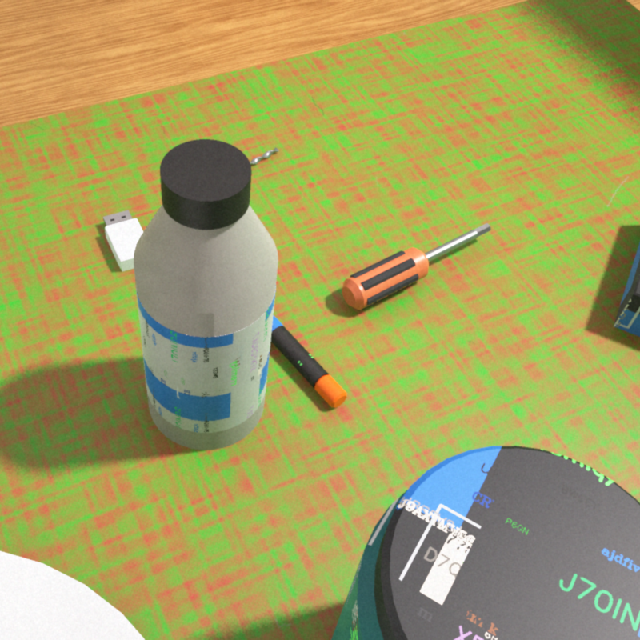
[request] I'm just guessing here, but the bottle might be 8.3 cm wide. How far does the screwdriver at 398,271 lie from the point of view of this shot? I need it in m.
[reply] Approximately 0.417 m
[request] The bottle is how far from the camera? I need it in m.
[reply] Approximately 0.291 m
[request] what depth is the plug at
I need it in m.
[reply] Approximately 0.433 m
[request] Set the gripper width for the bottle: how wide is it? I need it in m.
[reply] Approximately 0.05 m
